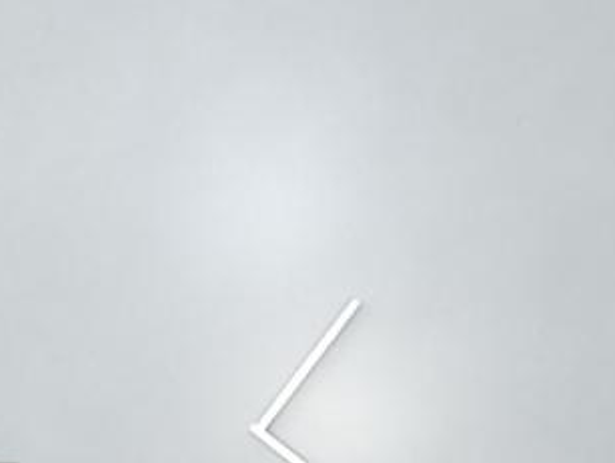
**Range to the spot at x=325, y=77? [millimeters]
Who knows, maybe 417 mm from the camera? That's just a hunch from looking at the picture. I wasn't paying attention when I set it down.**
409

